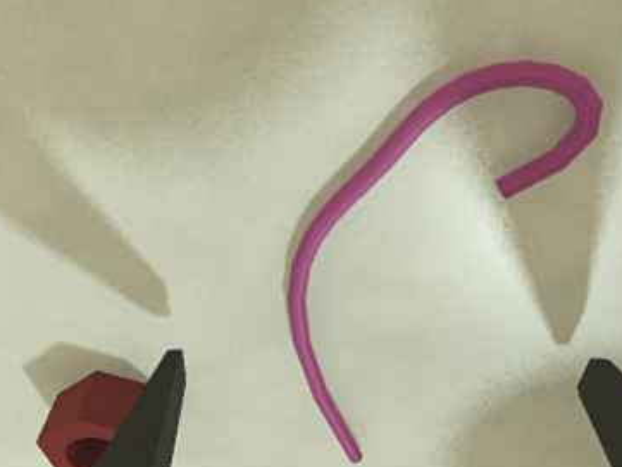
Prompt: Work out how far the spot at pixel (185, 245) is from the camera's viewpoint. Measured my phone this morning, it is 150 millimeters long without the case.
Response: ~107 millimeters.

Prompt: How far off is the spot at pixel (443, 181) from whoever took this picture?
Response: ~98 millimeters.

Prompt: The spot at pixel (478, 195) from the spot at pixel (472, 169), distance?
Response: ~5 millimeters.

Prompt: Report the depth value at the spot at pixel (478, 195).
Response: ~99 millimeters.

